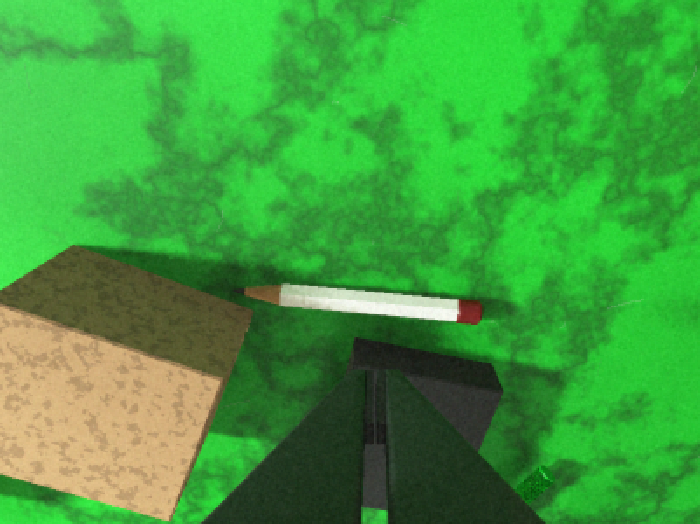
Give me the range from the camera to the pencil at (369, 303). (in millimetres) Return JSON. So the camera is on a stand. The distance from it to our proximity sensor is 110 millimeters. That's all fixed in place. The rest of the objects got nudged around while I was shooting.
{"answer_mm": 206}
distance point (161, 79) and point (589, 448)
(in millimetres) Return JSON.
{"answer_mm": 253}
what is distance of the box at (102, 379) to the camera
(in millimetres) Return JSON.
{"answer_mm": 172}
